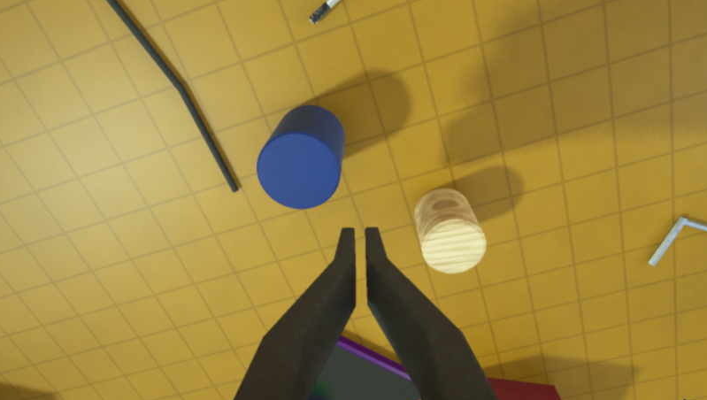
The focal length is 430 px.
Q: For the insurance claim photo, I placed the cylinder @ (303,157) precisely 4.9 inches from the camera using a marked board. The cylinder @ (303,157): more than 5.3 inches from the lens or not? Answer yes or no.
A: no
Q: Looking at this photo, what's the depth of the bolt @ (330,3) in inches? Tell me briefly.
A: The depth is 5.2 inches.
